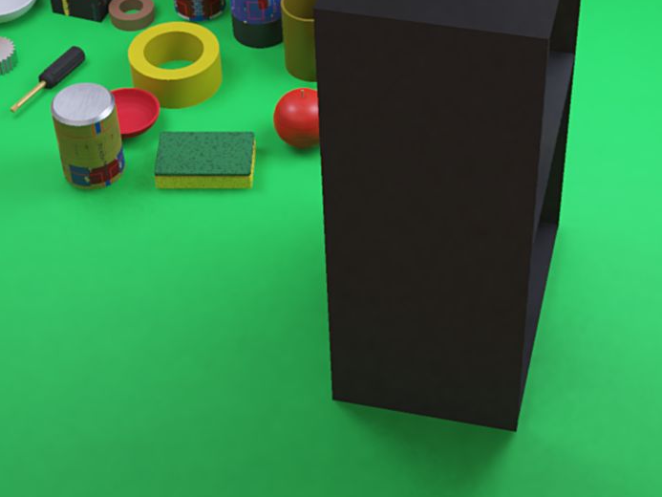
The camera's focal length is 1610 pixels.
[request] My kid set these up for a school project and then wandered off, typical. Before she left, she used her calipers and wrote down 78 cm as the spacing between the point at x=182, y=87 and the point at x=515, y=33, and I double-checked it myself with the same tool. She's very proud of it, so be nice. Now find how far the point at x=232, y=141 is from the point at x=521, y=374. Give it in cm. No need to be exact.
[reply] 53
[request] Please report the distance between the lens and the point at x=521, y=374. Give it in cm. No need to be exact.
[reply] 159
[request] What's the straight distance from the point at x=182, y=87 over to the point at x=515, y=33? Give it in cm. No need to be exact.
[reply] 78
